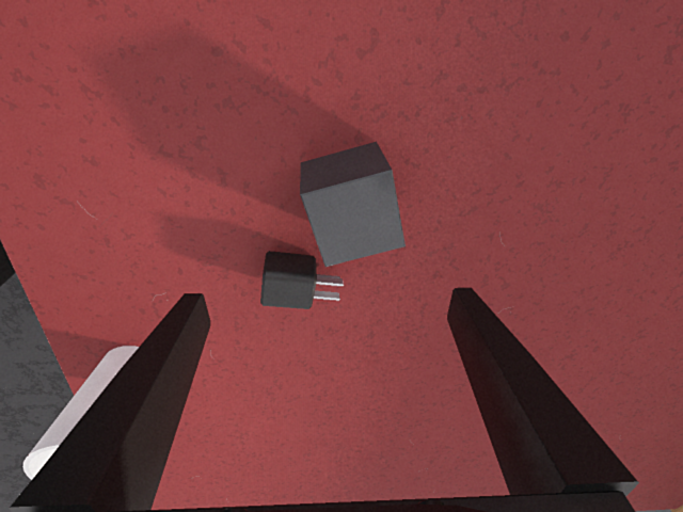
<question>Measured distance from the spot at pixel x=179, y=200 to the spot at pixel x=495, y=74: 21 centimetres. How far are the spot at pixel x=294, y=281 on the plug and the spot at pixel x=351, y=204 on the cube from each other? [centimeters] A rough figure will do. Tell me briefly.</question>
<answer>Straight line: 8 centimetres.</answer>
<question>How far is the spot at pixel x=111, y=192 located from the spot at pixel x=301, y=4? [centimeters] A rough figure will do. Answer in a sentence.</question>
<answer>It comes to 16 centimetres.</answer>
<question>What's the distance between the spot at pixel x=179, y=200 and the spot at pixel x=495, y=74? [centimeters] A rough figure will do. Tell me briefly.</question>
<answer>21 centimetres</answer>
